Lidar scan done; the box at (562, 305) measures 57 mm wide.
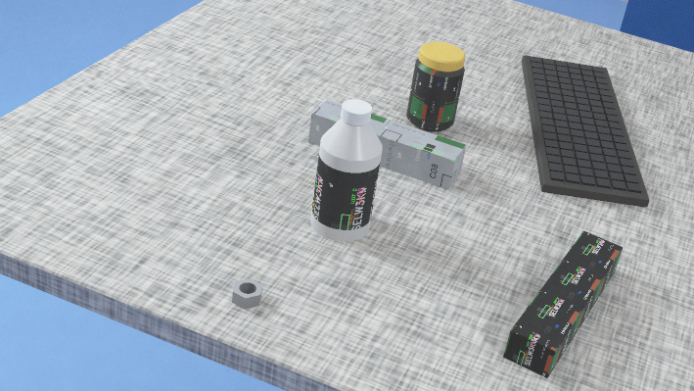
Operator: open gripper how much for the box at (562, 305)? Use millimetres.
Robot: 57
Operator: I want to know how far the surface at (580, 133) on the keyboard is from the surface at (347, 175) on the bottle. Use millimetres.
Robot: 478
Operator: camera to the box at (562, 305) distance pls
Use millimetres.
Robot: 1080
